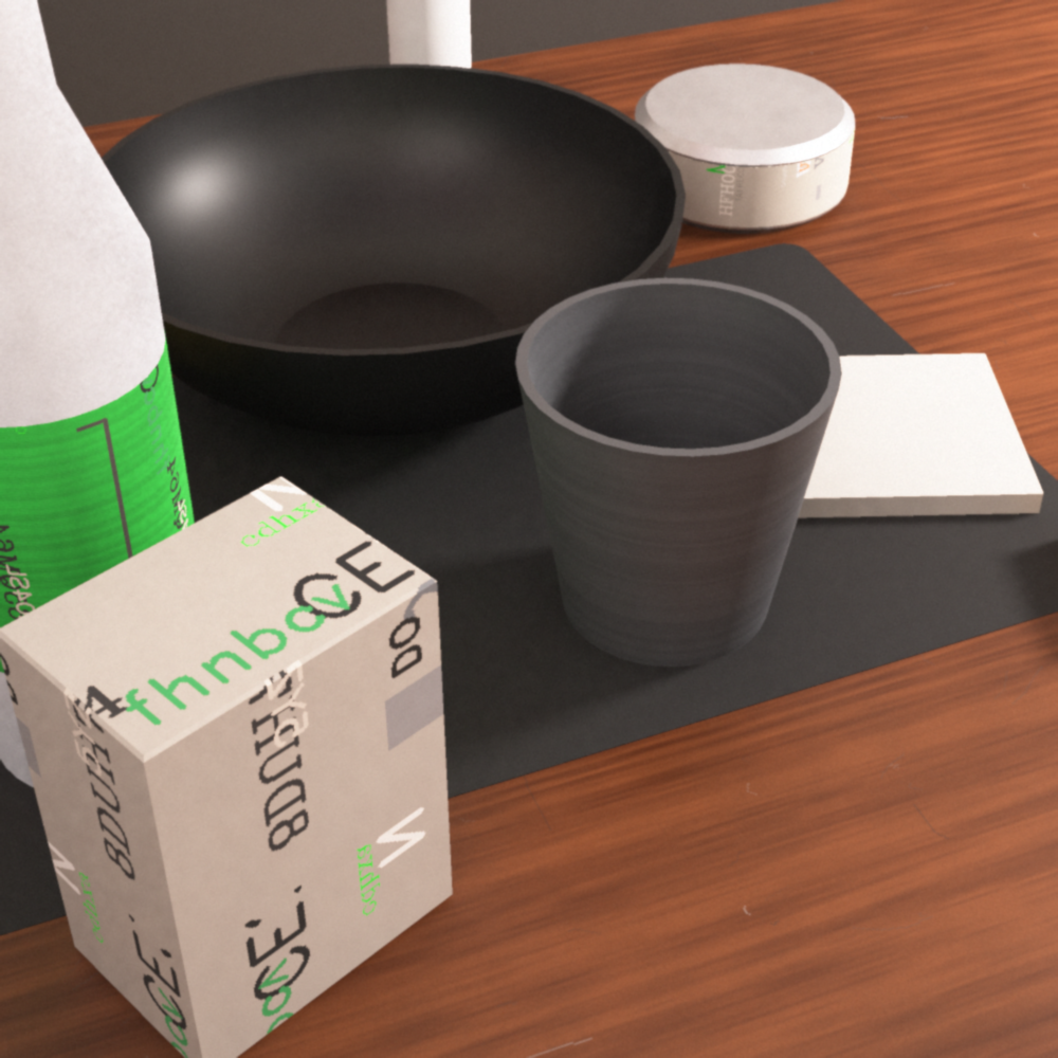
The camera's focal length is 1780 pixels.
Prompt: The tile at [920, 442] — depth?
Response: 56 cm.

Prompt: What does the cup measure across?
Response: 7 cm.

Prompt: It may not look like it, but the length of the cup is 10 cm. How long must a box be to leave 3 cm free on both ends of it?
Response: 16 cm.

